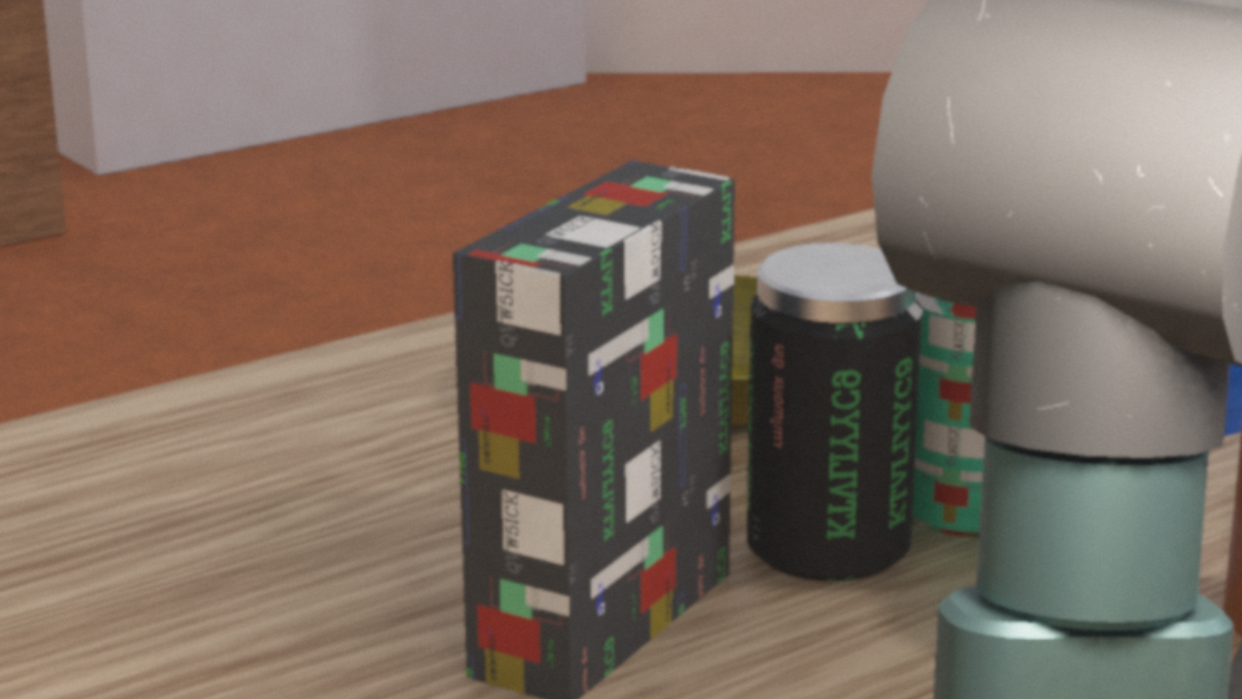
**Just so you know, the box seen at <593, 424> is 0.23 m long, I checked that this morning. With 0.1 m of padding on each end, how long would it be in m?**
Going by the figure you gave, it's 0.43 m.

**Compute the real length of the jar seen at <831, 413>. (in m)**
0.166 m.

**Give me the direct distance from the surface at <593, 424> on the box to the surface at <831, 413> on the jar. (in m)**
I get 0.153 m.

